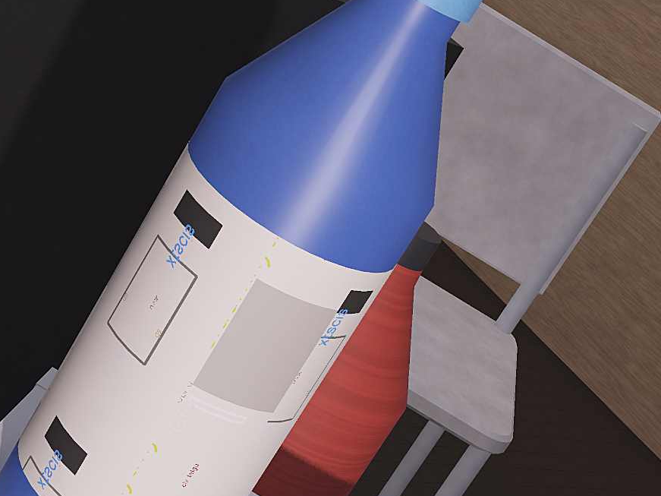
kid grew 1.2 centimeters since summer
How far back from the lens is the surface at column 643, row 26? 388.3 centimeters.
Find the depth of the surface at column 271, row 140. 39 centimeters.
